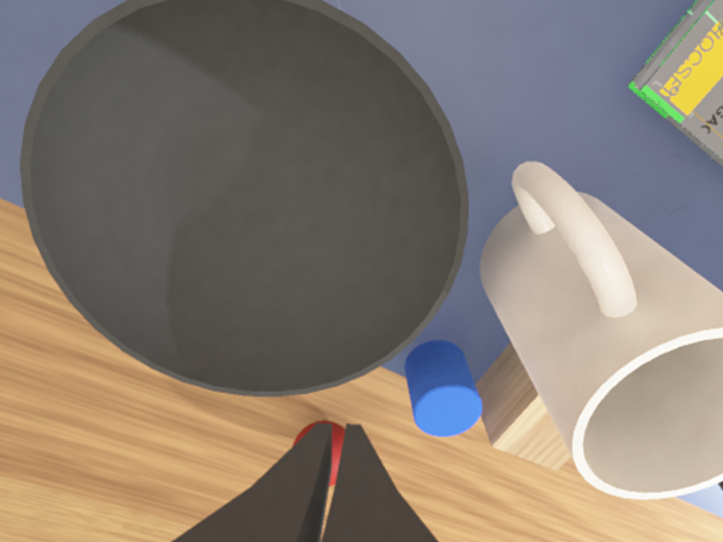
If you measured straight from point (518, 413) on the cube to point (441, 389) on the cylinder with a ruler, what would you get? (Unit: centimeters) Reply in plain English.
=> Close to 3.9cm.
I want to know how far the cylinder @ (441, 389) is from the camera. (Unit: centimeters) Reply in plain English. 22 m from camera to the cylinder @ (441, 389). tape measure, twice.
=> I think there's been a mix-up: it looks like 21.8cm, not 22 m.
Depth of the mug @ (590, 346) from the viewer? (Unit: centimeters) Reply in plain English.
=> Close to 13.9cm.
